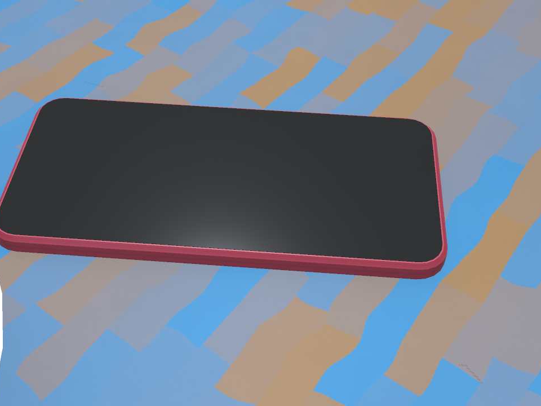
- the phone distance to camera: 278 millimeters
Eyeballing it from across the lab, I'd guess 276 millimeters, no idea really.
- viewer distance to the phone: 278 millimeters
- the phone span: 153 millimeters
